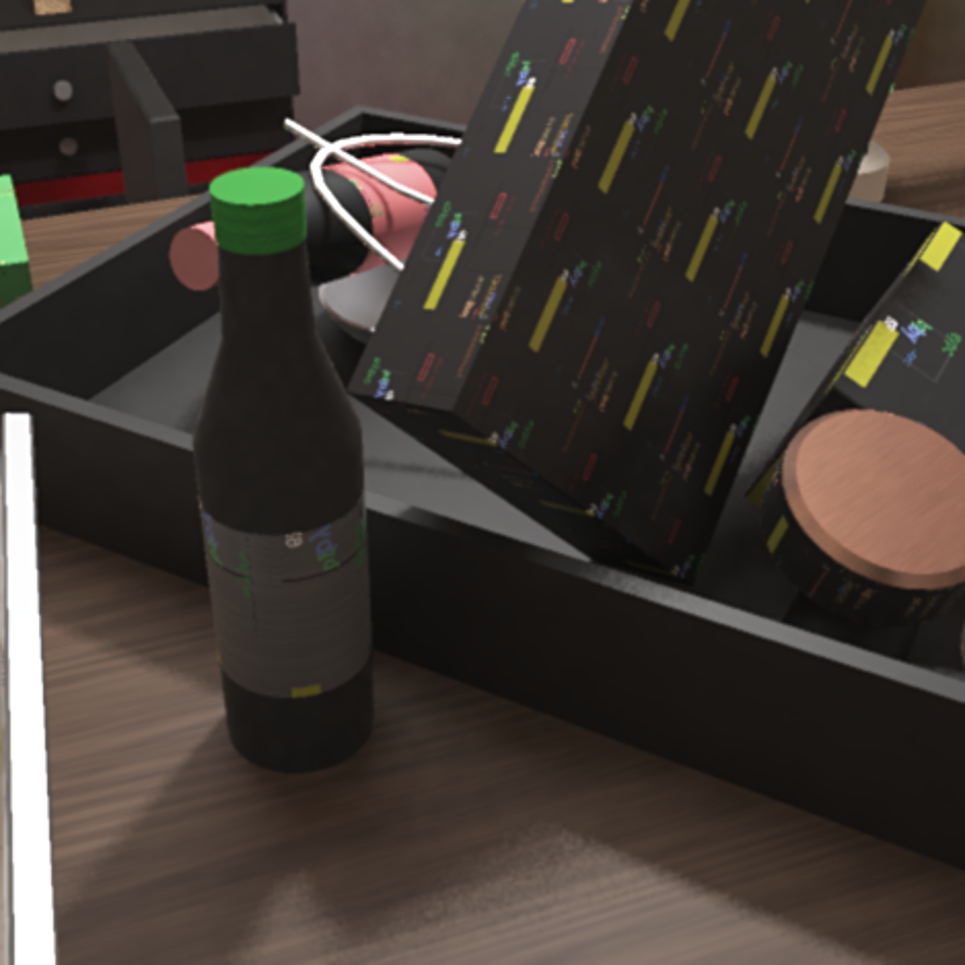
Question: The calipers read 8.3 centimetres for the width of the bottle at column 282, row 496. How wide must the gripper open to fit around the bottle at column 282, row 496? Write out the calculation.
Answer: True size ≈ 8.3 cm (your figure)
There's nothing to calculate: the width is 8.3 cm.
